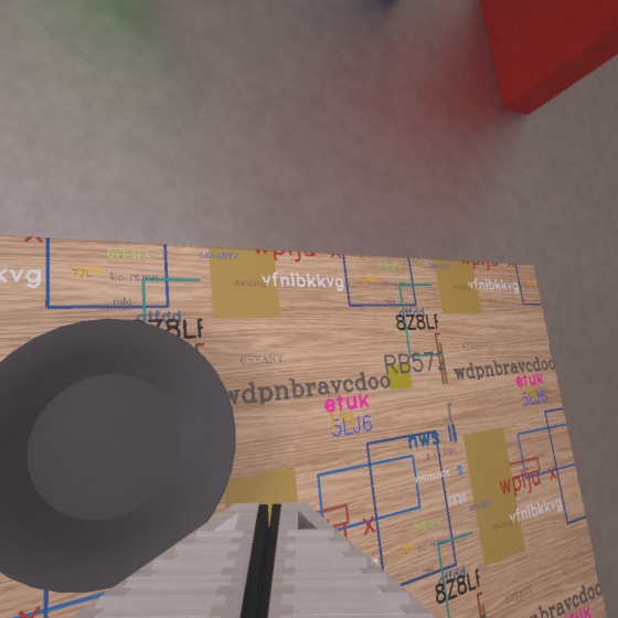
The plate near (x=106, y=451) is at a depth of 12 inches.
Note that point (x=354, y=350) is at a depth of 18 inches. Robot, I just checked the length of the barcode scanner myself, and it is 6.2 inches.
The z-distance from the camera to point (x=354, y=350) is 18 inches.
